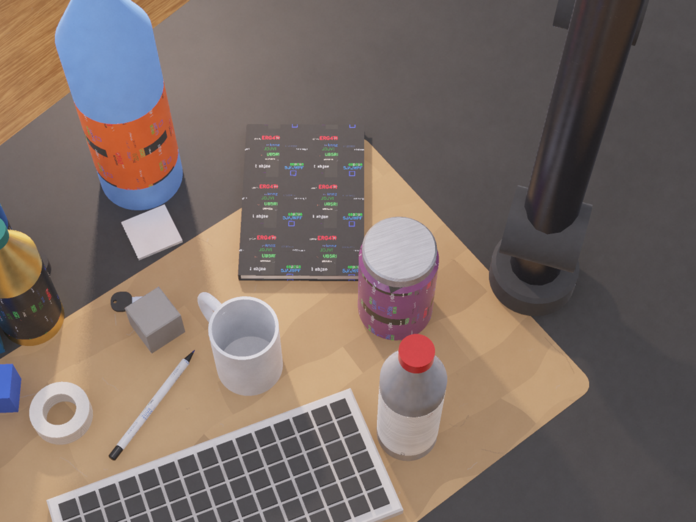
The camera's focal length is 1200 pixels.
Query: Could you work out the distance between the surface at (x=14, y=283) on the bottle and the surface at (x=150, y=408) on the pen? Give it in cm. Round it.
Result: 18
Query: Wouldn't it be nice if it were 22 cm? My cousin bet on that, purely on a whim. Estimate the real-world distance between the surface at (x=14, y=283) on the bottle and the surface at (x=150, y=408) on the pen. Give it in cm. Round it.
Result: 18
